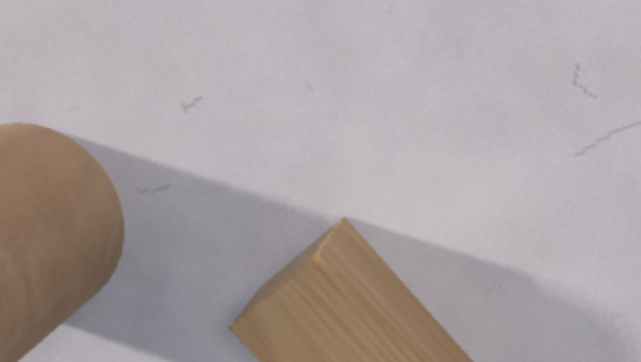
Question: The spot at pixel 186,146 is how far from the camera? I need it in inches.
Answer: 10.2

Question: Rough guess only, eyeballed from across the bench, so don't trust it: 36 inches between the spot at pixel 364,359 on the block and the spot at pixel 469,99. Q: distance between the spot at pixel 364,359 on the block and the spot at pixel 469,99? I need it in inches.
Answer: 2.3

